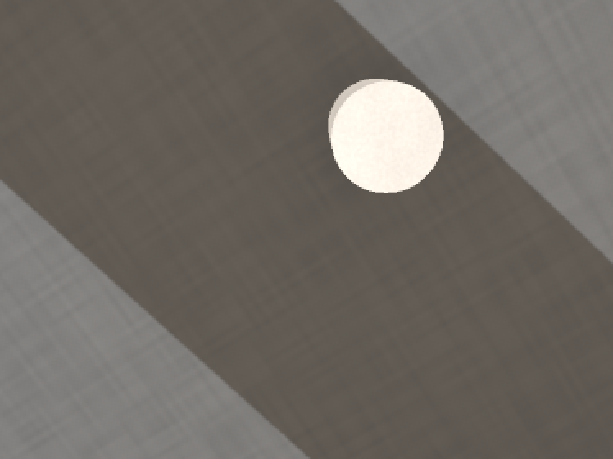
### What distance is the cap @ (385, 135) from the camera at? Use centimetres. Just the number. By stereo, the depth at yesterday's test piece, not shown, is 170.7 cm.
14

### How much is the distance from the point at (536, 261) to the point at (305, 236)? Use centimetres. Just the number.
5.9

